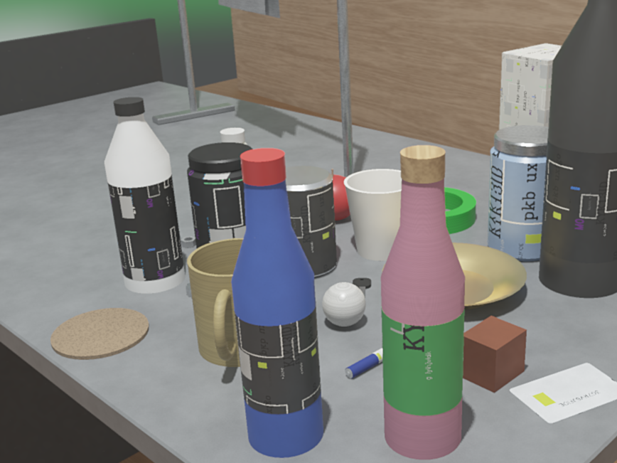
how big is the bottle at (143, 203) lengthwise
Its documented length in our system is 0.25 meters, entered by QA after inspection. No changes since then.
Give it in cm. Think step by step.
Real size = 25.0 cm (your figure)
No estimate is needed, so the answer is 25.0 cm.
